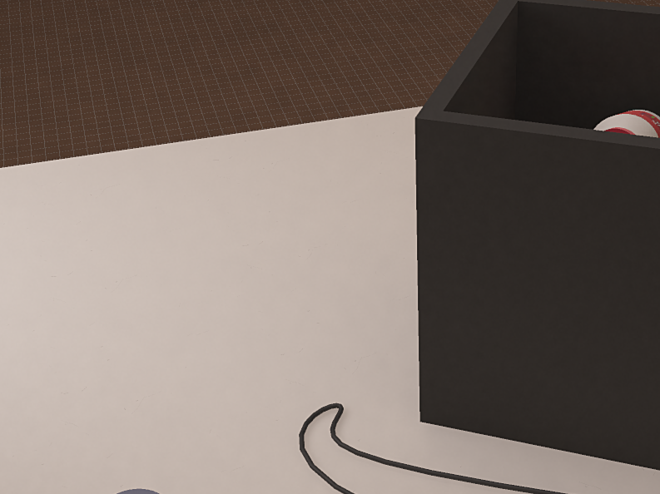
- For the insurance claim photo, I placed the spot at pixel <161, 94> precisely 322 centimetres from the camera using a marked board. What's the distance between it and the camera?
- 322 centimetres
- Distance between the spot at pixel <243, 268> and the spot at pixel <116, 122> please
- 200.9 centimetres
